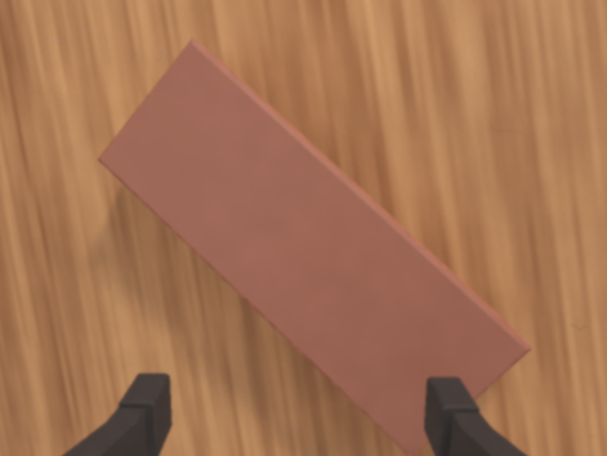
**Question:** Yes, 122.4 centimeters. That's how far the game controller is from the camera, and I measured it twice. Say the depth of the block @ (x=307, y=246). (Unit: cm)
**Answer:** 14.7 centimeters

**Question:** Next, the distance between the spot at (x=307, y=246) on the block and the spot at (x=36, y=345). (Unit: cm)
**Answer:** 10.9 centimeters

